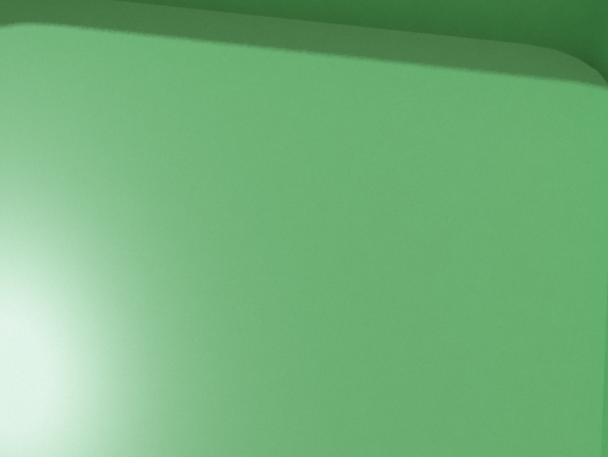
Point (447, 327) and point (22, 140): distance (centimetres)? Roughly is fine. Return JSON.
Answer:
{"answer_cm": 13}
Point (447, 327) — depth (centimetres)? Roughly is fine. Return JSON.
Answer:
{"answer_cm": 27}
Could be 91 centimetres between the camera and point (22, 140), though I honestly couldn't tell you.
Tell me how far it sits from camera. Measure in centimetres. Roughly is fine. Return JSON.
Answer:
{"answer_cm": 33}
